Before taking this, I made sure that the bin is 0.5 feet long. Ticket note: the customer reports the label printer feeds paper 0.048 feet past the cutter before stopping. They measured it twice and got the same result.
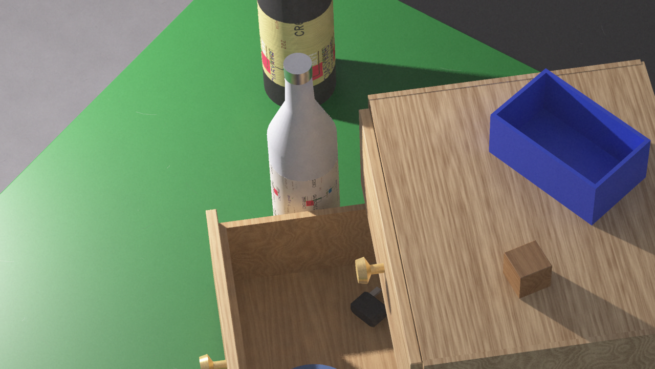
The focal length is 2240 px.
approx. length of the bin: 0.5 feet
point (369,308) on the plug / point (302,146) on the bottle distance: 0.7 feet
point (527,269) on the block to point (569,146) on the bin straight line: 0.6 feet
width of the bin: 0.3 feet
